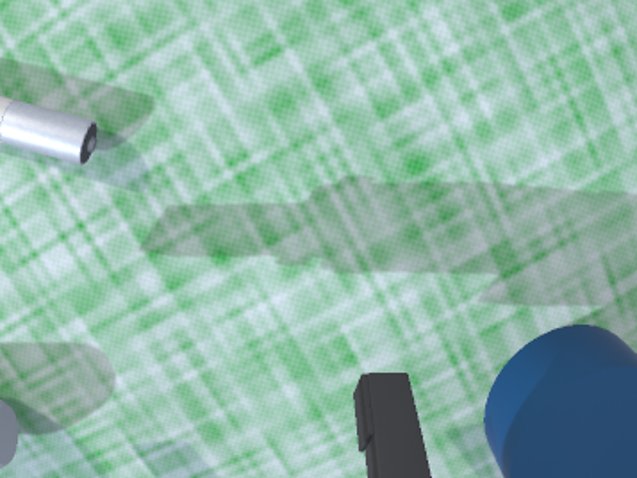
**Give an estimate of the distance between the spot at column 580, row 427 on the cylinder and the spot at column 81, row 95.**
140 mm

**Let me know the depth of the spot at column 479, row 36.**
142 mm

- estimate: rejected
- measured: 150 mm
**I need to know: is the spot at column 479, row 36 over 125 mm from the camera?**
yes

